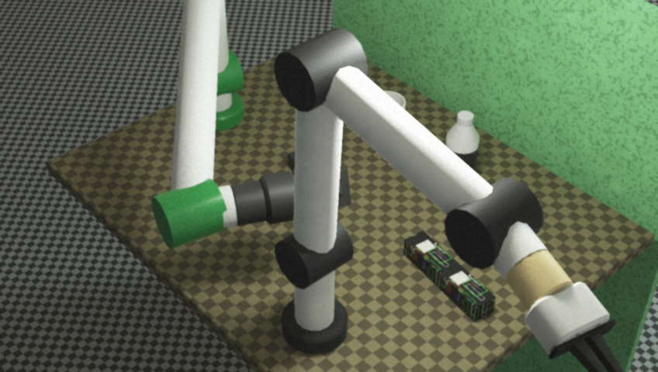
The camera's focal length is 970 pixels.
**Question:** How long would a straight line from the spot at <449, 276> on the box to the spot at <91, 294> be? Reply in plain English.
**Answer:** The distance from the spot at <449, 276> on the box to the spot at <91, 294> is 1.37 m.

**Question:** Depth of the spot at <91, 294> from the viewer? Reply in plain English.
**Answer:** Measured from the camera, the spot at <91, 294> is 2.71 m away.

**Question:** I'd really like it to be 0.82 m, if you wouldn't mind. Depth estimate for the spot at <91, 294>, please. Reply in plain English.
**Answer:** The depth of the spot at <91, 294> is 2.71 m.

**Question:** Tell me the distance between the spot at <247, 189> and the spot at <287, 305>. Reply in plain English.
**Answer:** The distance from the spot at <247, 189> to the spot at <287, 305> is 0.21 m.

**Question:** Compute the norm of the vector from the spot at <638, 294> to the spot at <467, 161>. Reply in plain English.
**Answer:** The Euclidean distance from the spot at <638, 294> to the spot at <467, 161> measures 0.47 m.

